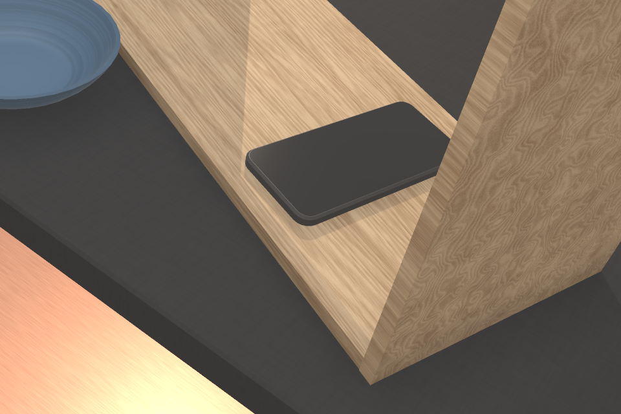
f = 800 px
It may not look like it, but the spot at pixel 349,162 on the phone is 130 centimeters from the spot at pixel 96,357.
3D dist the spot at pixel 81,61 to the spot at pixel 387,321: 36.5 centimeters
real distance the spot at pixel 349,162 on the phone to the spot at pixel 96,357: 130 centimeters
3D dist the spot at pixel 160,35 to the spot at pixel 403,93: 22.4 centimeters
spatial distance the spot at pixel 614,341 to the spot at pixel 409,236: 16.3 centimeters
